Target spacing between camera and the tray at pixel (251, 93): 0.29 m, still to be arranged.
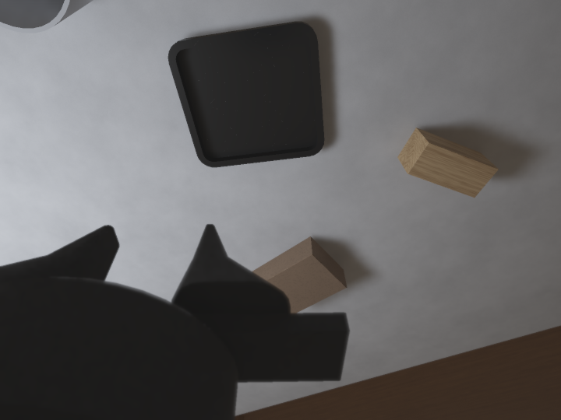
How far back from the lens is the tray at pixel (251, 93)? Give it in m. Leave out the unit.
0.34
